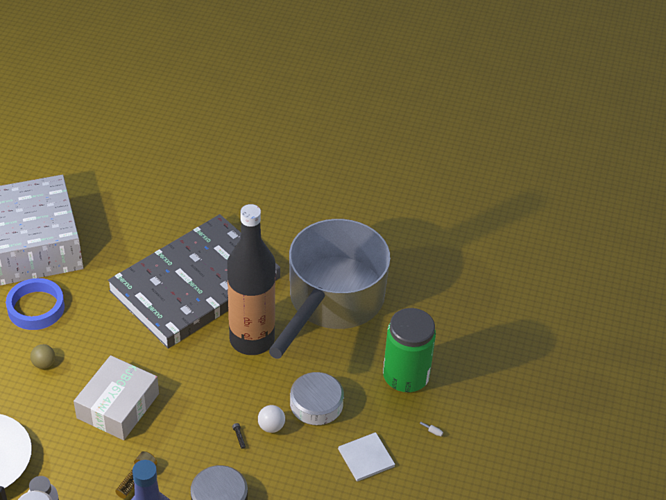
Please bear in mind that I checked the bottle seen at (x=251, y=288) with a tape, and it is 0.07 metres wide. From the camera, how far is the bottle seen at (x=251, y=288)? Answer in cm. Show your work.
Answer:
Actual span = 7.0 cm (from the question)
Edges: (227, 279), (275, 279)
Span in the image = 275 - 227 = 48 px
Focal length ~ 1320 px
Depth = focal length * actual span / span in the image = 1320 * 7.0 / 48 = 192.5 cm
